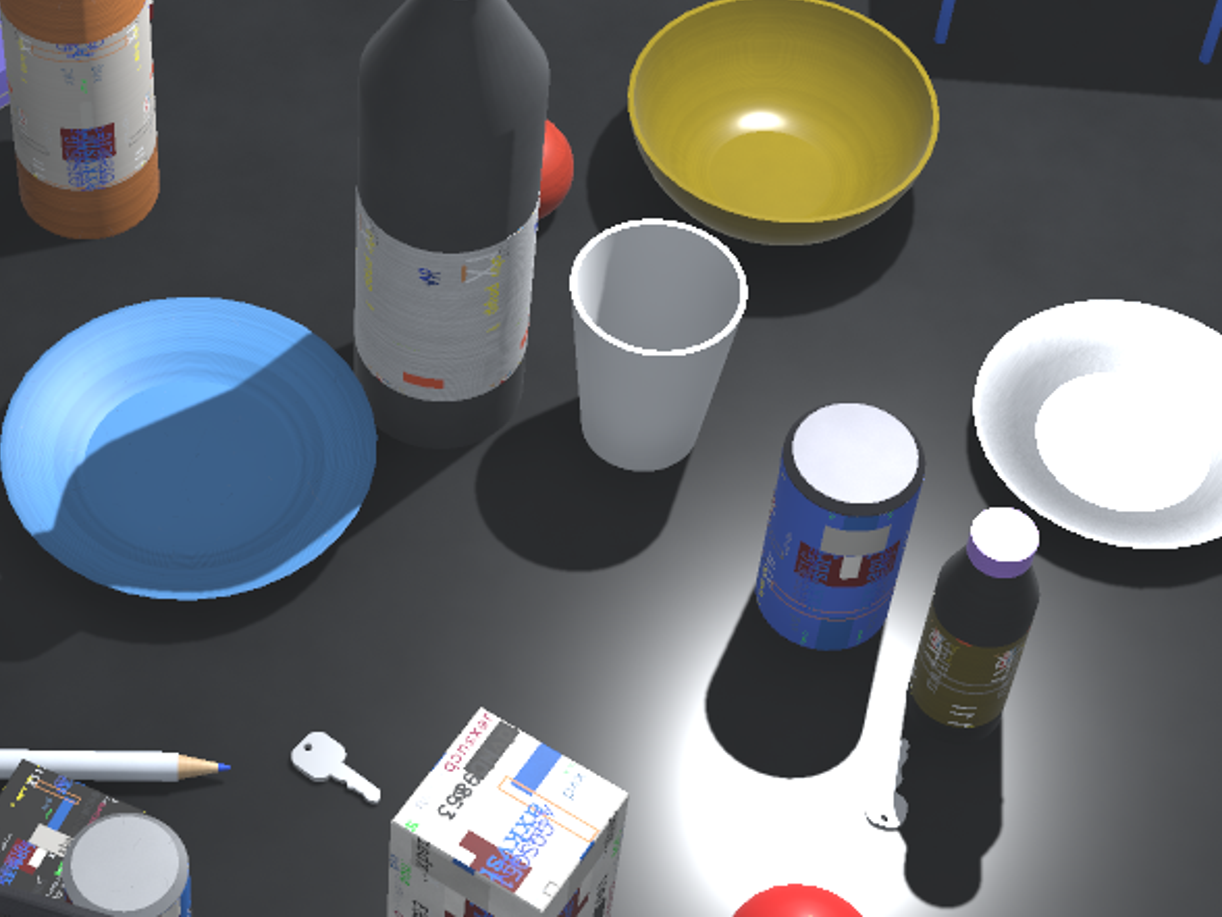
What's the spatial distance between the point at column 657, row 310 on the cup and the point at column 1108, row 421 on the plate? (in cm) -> 24 centimetres.
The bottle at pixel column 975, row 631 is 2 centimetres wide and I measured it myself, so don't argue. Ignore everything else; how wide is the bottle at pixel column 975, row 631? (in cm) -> 2 centimetres.
